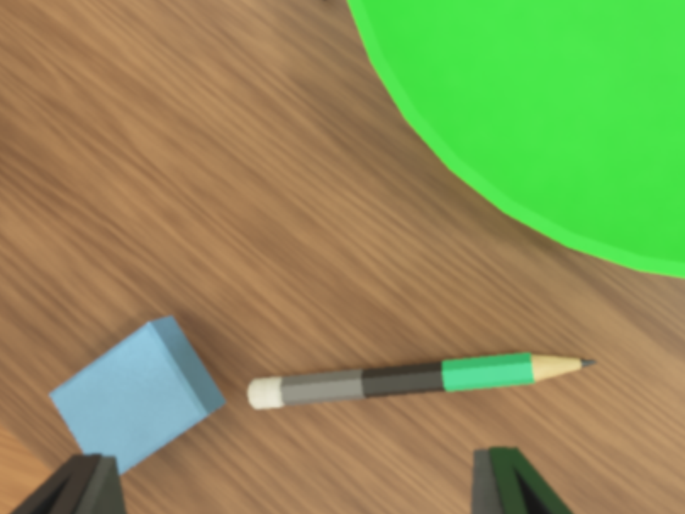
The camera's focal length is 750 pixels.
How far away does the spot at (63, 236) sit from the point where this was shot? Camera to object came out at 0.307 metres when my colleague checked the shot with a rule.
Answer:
0.307 metres
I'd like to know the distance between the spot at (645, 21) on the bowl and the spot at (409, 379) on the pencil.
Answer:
~0.149 metres
